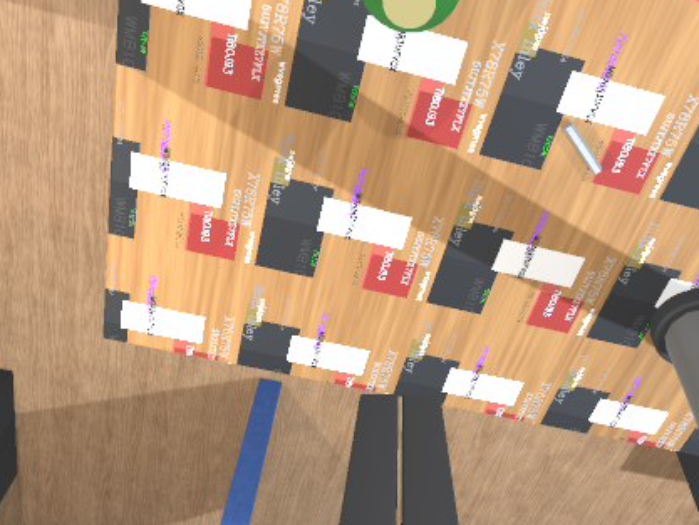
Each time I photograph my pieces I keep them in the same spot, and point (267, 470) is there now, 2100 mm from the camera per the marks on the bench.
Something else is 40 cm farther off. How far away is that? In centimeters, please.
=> 250 cm
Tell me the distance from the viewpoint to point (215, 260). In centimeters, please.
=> ~68.1 cm
